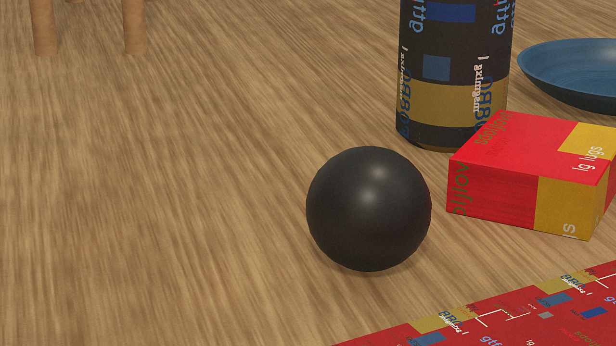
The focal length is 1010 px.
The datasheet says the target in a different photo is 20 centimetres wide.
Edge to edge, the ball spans 5.5 centimetres.
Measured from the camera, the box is 48.6 centimetres away.
